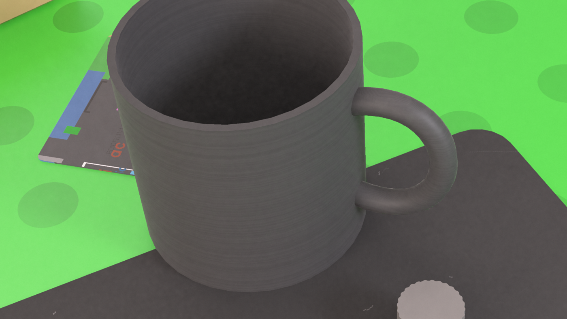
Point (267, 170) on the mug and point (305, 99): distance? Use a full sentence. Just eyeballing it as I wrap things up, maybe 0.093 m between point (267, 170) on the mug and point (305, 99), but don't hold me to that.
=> The Euclidean distance from point (267, 170) on the mug to point (305, 99) measures 0.09 m.
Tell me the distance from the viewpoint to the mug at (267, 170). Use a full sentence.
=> Measured from the camera, the mug at (267, 170) is 0.361 m away.
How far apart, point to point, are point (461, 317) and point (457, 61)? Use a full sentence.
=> A straight line from point (461, 317) to point (457, 61) would be 0.16 m long.
